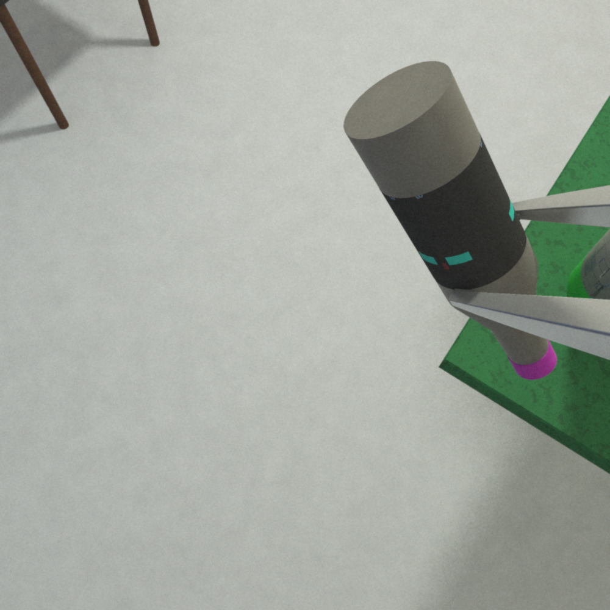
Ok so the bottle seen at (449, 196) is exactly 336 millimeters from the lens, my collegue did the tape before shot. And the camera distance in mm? 336 millimeters
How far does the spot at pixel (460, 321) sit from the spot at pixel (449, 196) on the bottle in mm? 1331 millimeters
